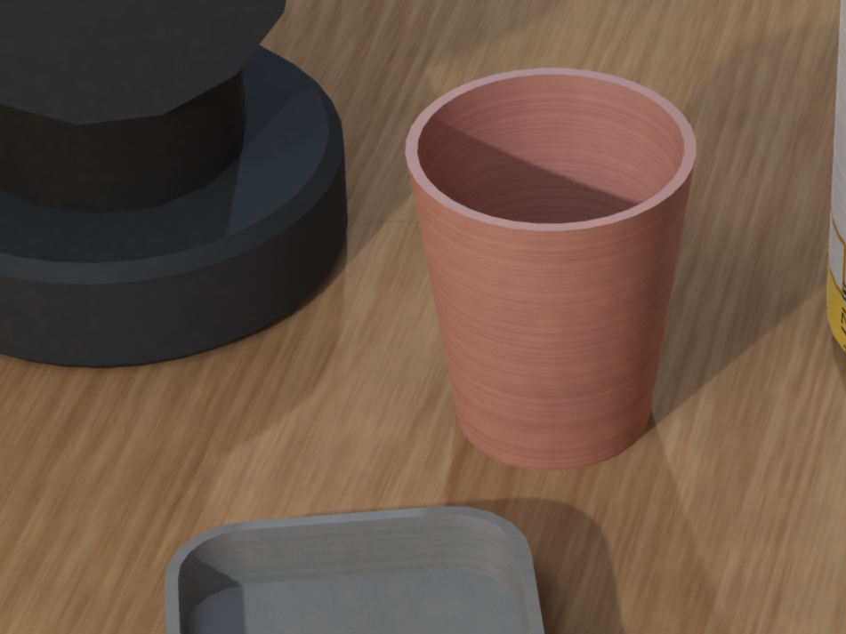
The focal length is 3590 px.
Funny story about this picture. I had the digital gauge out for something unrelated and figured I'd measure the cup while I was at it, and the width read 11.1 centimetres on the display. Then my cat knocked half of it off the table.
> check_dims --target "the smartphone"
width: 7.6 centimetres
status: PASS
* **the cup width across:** 11.1 centimetres
